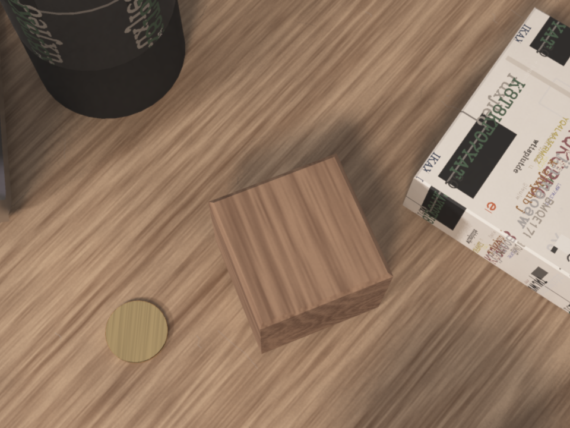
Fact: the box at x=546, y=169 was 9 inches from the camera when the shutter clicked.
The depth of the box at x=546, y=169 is 9 inches.
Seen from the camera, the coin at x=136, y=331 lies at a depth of 9.2 inches.
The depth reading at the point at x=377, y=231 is 9.7 inches.
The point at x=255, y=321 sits 8.3 inches from the camera.
